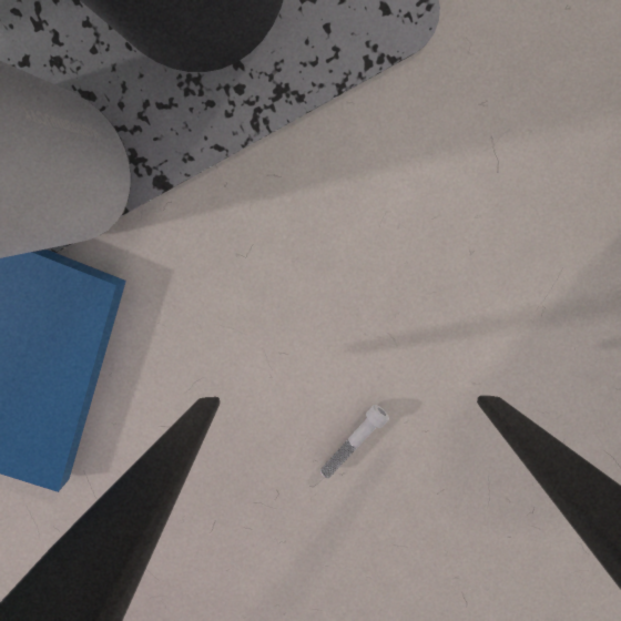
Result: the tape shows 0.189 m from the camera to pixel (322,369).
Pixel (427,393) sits 0.193 m from the camera.
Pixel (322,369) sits 0.189 m from the camera.
